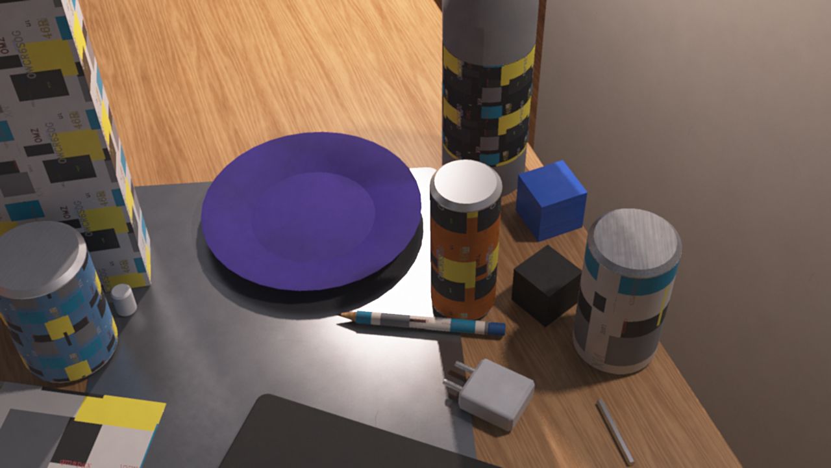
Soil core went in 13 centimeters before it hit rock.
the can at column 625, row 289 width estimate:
6.4 centimeters
